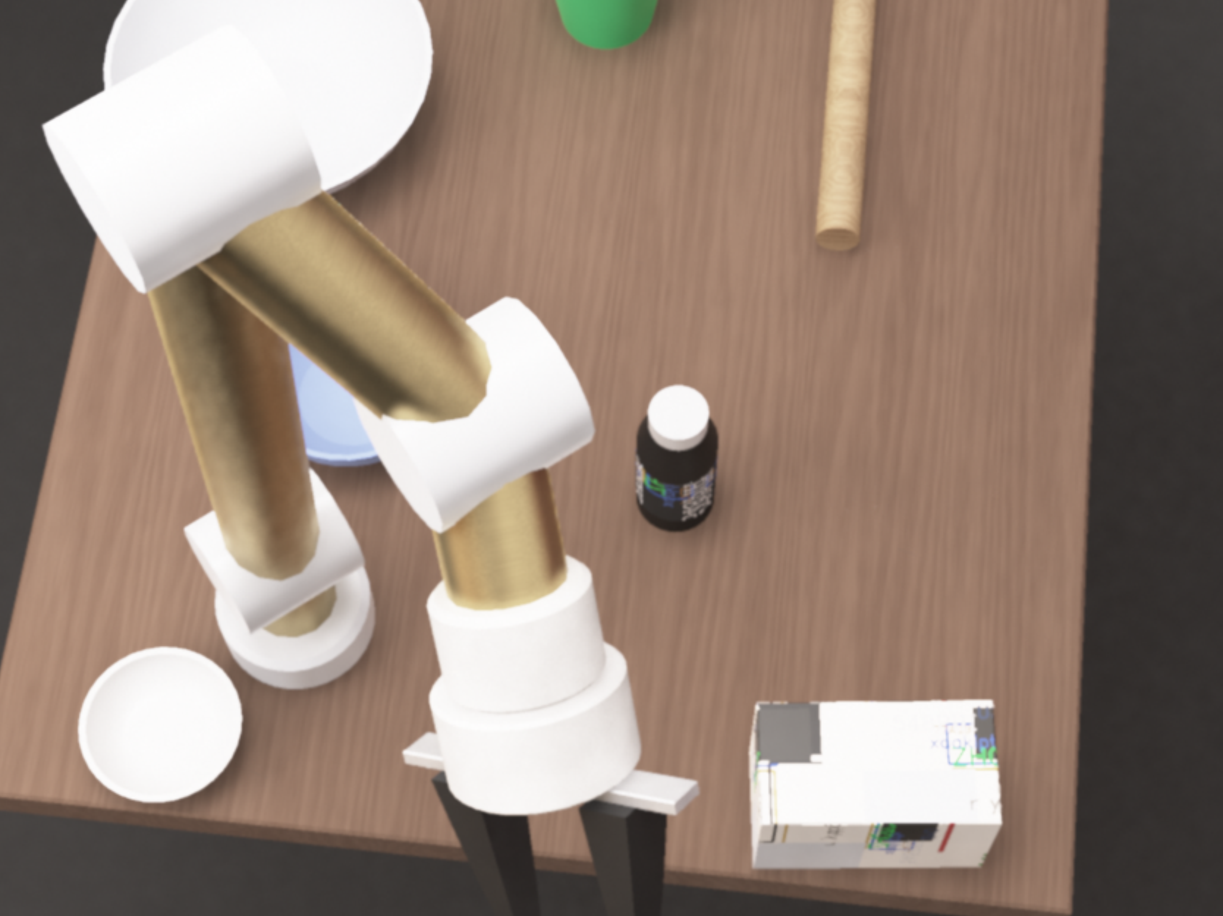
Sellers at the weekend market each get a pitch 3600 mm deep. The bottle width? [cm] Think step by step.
Distance from the camera ≈ 123.2 cm
Opposite edges: (637, 459), (716, 459)
Size in pixels = 716 - 637 = 79 px
Focal length ≈ 2390 px
Real size = distance from the camera * size in pixels / focal length = 123.2 * 79 / 2390 = 4.1 cm
